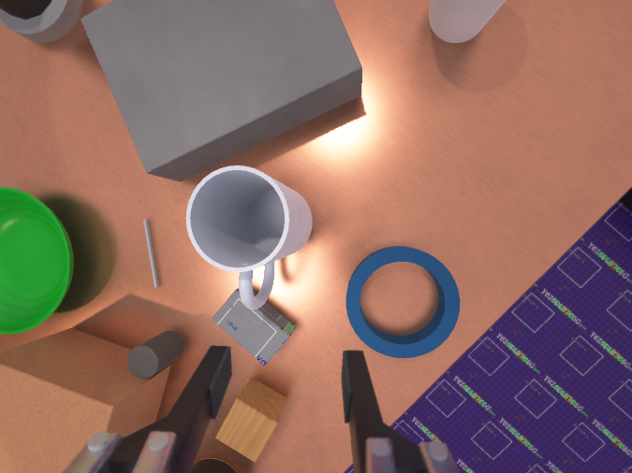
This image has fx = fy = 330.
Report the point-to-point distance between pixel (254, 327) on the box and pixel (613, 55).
roughly 0.408 m
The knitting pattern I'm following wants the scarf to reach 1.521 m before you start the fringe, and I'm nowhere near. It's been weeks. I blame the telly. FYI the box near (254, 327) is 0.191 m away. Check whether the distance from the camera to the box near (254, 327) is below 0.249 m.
yes
